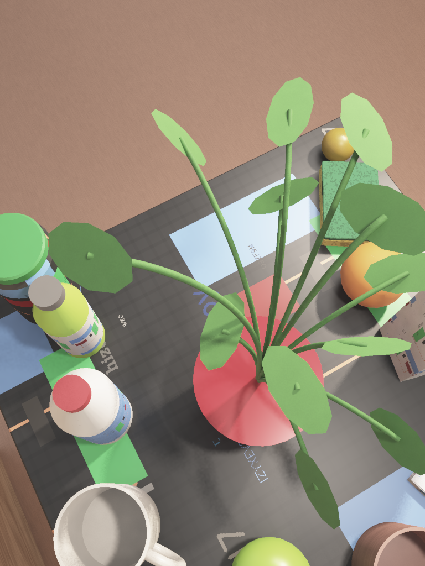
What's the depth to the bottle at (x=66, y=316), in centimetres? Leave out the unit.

53

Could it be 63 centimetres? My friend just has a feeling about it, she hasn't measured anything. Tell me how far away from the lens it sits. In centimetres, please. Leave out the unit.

53

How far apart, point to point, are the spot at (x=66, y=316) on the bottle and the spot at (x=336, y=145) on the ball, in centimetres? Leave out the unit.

39.5

